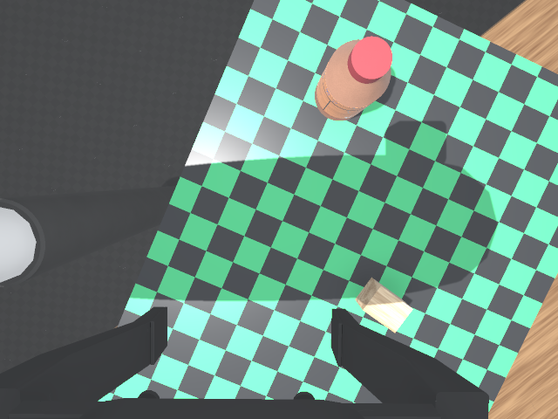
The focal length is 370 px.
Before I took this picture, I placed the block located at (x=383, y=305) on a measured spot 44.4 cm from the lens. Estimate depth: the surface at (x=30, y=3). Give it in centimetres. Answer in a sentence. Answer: The surface at (x=30, y=3) has a depth from the camera of 129.1 cm.
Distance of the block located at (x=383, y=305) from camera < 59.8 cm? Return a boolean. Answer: true
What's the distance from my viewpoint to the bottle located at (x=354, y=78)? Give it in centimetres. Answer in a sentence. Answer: The depth at the bottle located at (x=354, y=78) is 33.3 cm.
